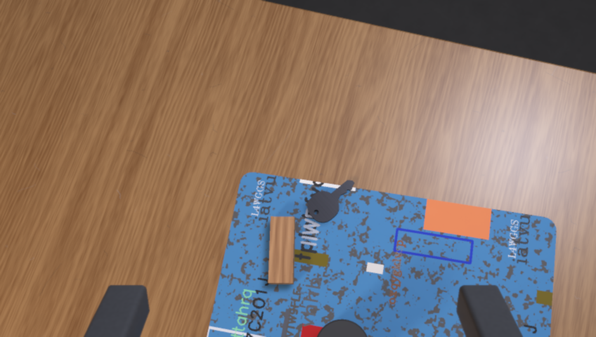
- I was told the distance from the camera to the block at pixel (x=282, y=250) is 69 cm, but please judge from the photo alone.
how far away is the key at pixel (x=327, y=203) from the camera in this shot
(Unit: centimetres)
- roughly 47 centimetres
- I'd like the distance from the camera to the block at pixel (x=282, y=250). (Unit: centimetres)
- roughly 45.4 centimetres
